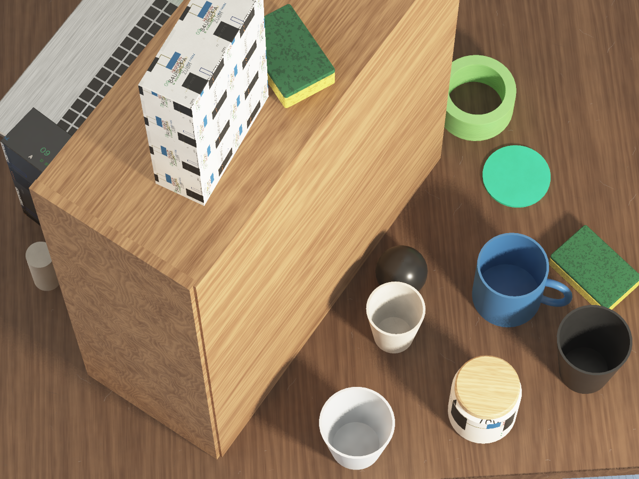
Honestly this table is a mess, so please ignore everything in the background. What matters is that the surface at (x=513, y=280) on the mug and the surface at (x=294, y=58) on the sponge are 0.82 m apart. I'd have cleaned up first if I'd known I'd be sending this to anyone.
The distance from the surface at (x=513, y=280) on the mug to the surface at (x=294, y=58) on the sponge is 0.82 m.
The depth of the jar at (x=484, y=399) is 3.08 m.
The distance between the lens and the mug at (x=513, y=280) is 3.3 m.
